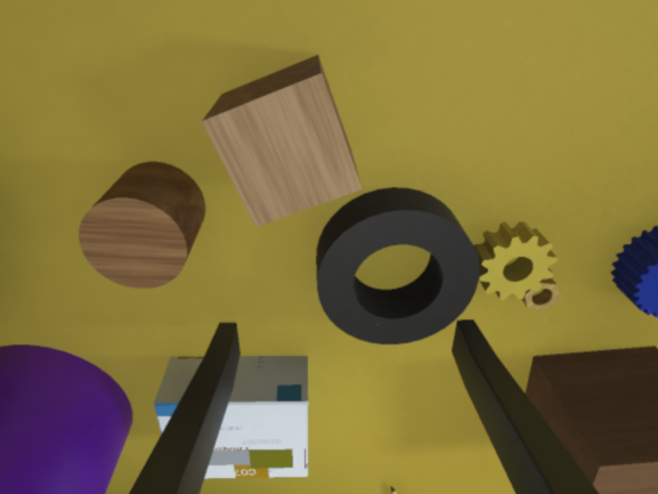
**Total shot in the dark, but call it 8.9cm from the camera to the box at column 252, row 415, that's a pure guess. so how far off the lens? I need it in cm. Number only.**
18.2

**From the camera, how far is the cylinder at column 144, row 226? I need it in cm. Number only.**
13.4

